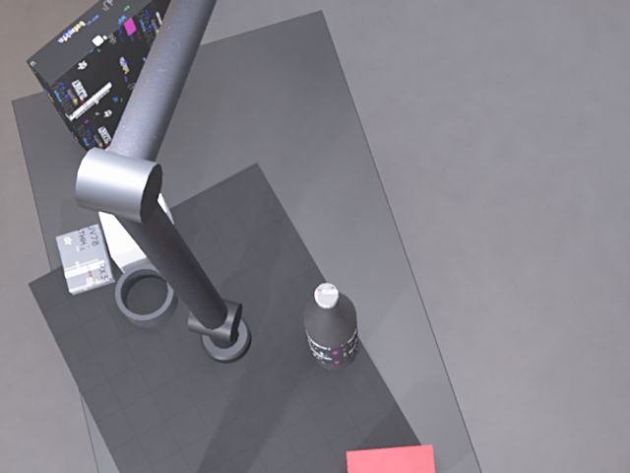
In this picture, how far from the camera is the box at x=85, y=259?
~1.83 metres

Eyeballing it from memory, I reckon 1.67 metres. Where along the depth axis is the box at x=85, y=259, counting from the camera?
~1.83 metres

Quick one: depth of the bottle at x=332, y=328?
~1.57 metres

